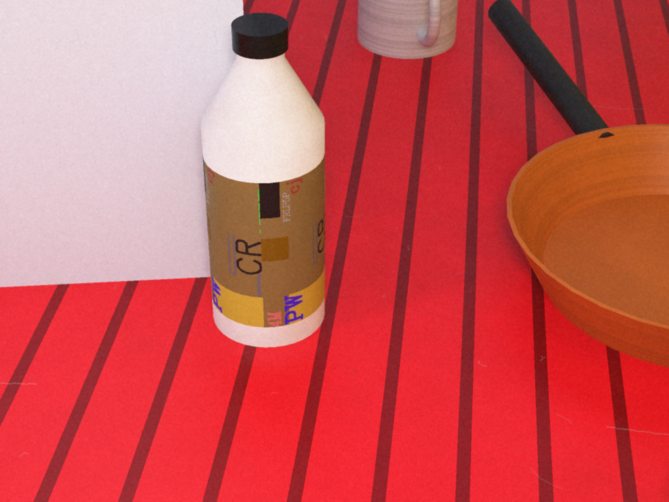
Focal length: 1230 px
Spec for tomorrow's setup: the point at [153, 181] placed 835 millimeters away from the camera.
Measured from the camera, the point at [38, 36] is 680 millimeters away.
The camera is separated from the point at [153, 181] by 739 millimeters.
